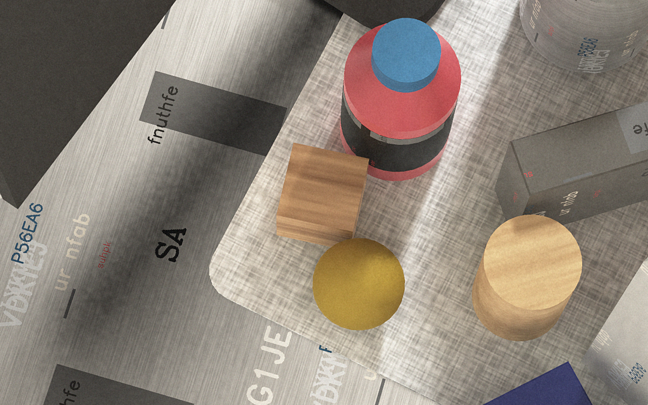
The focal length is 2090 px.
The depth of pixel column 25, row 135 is 83.9 centimetres.
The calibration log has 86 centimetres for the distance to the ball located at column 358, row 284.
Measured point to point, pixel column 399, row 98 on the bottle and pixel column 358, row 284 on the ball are 8 centimetres apart.
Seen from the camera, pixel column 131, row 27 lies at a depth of 80.4 centimetres.
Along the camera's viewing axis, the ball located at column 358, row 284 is 86 centimetres out.
